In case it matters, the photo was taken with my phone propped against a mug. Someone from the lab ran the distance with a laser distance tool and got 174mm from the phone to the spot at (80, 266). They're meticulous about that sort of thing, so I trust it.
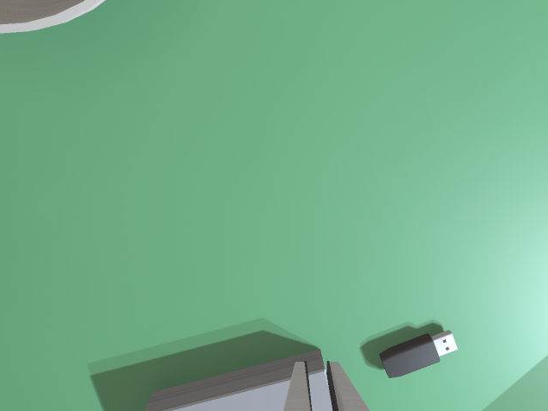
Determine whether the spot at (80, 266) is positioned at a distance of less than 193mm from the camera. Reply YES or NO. YES
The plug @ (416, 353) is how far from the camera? around 177mm
